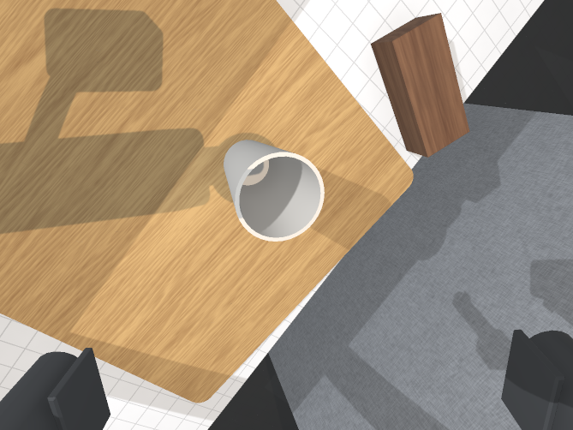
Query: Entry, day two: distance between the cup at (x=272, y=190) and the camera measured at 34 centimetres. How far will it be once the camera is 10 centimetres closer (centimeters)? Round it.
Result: 24
